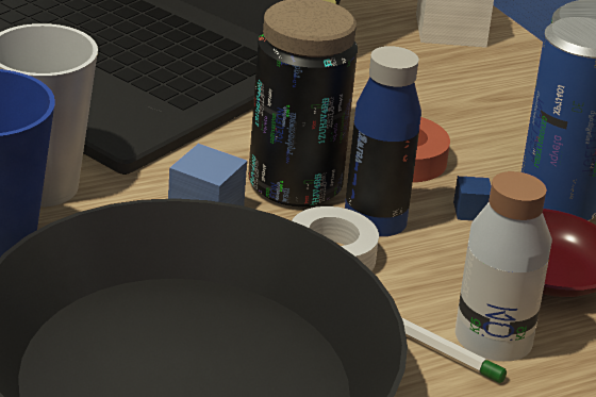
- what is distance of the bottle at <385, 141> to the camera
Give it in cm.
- The depth of the bottle at <385, 141> is 94.3 cm.
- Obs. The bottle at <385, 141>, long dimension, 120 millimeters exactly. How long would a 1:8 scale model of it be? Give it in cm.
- Going by the figure you gave, it's 1.5 cm.
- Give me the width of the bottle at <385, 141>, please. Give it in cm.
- The span of the bottle at <385, 141> from edge to edge is 4 cm.
